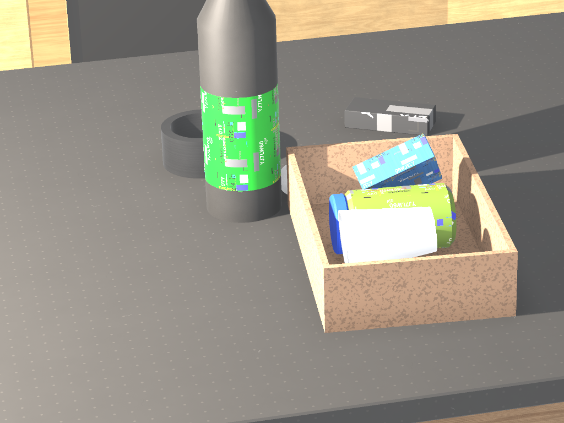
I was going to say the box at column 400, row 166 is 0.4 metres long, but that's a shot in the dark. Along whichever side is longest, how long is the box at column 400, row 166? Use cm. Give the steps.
Distance ~ 211.1 cm
Endpoints: (362, 188), (434, 155)
Size in the image = sqrt((434 - 362)**2 + (188 - 155)**2) = 79 px
Focal length ~ 1930 px
Actual size = distance * size in the image / focal length = 211.1 * 79 / 1930 = 8.6 cm
